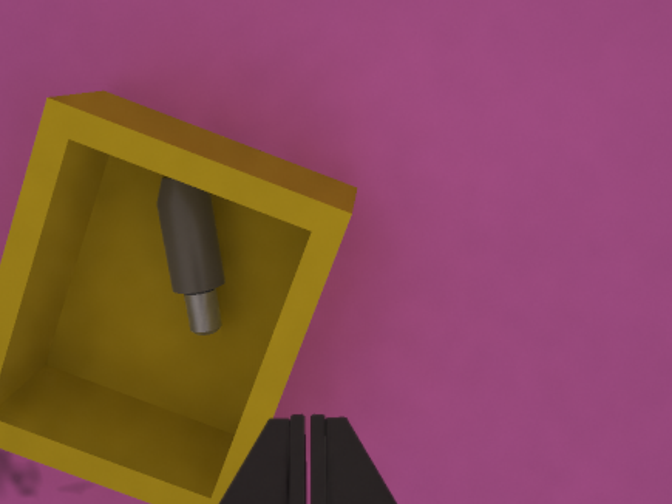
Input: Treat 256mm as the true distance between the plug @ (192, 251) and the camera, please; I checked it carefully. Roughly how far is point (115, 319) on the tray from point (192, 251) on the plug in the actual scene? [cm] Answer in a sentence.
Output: In the real scene, point (115, 319) on the tray and point (192, 251) on the plug are separated by 4.6 cm, point to point.
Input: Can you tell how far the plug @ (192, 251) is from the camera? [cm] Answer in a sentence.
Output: The range from the camera to the plug @ (192, 251) is 25.6 cm.
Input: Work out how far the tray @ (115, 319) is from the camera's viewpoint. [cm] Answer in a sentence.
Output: The range from the camera to the tray @ (115, 319) is 28.1 cm.
